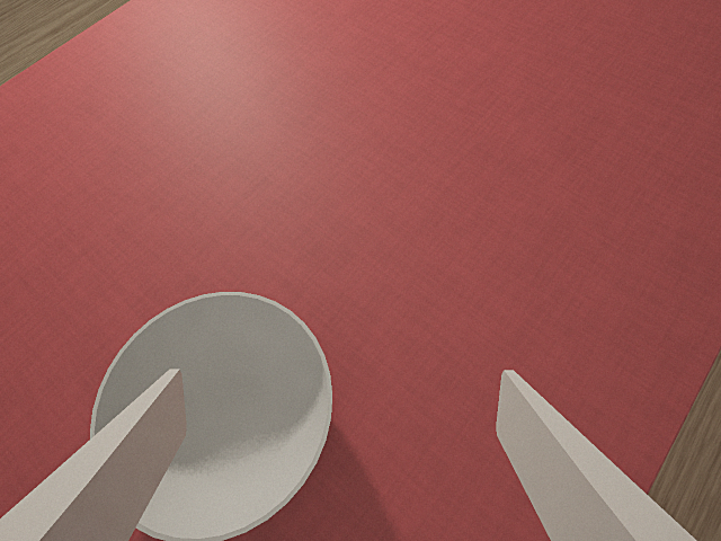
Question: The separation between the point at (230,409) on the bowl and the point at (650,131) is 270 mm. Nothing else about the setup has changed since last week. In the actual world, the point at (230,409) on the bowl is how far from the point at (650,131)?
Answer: 270 mm.

